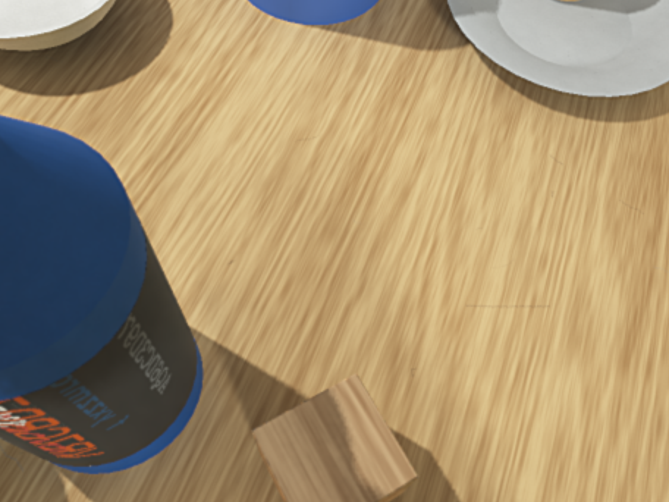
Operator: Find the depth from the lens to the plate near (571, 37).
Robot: 33.9 cm
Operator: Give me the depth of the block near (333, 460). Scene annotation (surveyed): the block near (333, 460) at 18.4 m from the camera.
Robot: That 18.4 m doesn't fit this picture. I'd estimate 18.4 cm.
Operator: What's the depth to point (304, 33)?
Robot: 33.6 cm
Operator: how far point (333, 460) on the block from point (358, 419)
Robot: 1.5 cm
